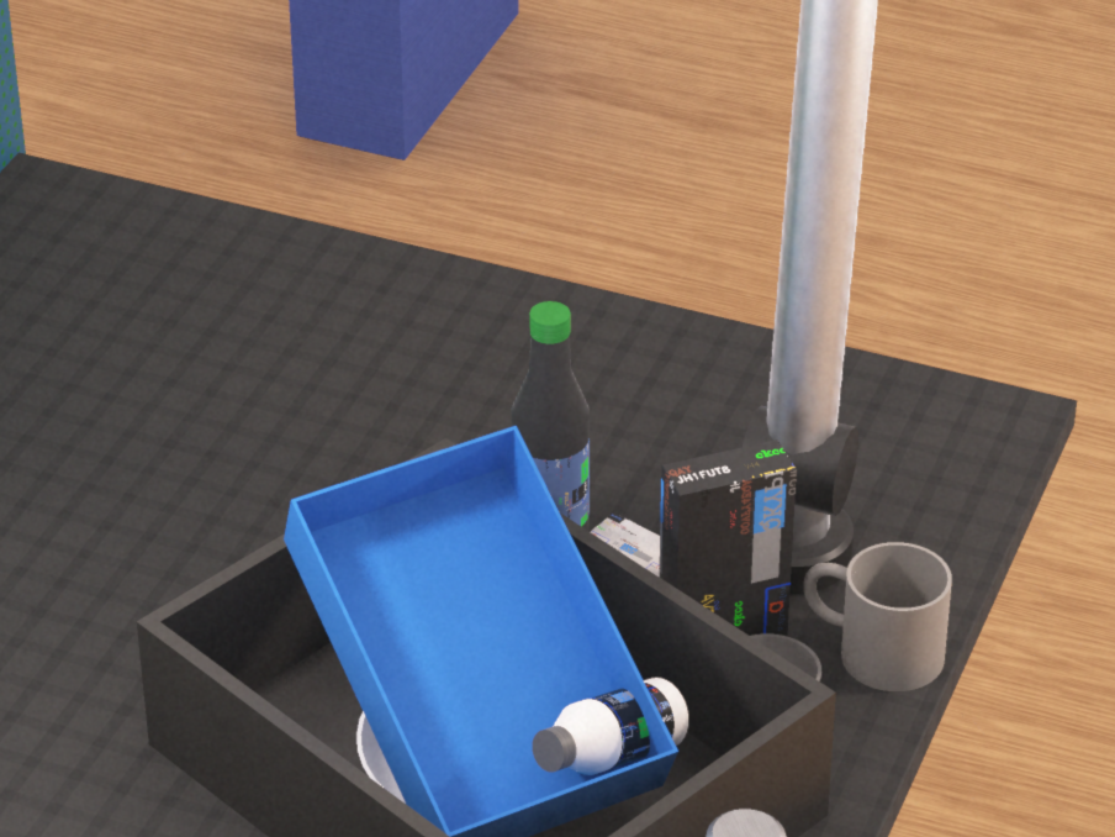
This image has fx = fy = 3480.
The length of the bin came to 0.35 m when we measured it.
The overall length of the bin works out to 0.35 m.
